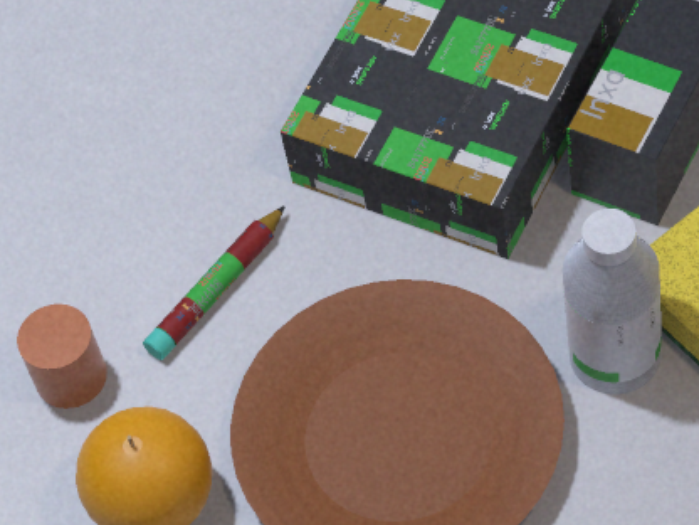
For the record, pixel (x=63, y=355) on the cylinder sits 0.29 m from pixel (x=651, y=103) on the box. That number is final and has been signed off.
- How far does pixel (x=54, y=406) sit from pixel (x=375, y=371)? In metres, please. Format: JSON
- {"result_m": 0.15}
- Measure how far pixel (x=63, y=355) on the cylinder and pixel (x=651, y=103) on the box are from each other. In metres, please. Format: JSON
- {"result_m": 0.29}
